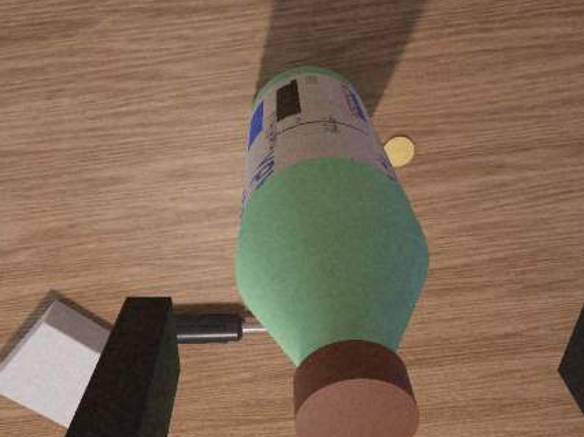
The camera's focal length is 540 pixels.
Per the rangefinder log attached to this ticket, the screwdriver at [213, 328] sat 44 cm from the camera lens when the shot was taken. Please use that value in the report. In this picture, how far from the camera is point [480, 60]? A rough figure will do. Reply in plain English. The depth is 36 cm.
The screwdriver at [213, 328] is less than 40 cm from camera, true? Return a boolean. False
